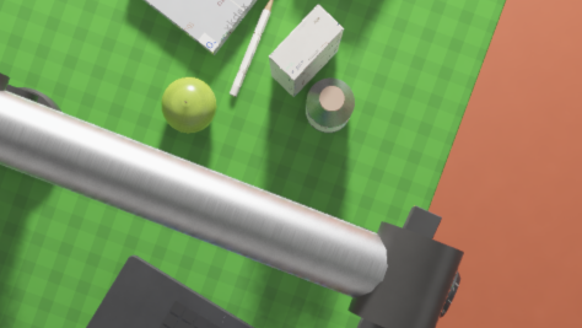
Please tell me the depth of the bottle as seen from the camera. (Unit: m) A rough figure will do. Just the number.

1.2

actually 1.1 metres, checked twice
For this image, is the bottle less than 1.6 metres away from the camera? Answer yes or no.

Yes

